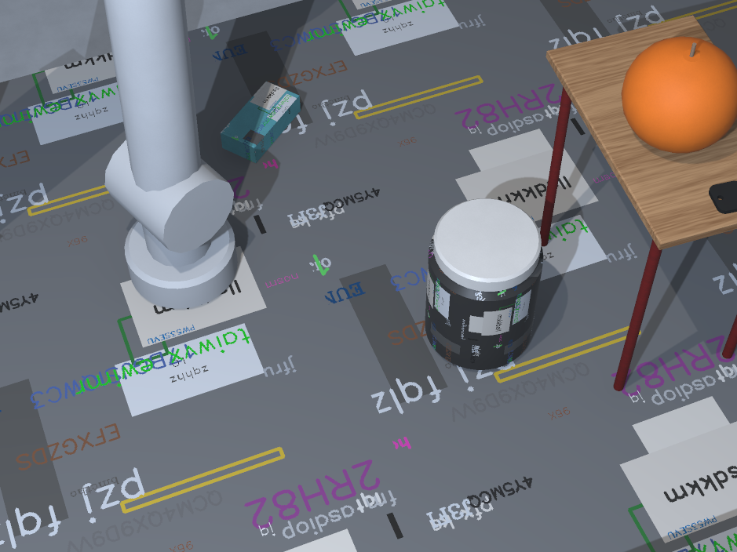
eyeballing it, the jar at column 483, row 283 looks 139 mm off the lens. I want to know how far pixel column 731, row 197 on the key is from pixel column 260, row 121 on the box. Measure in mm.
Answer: ~451 mm
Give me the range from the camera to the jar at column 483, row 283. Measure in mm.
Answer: ~948 mm
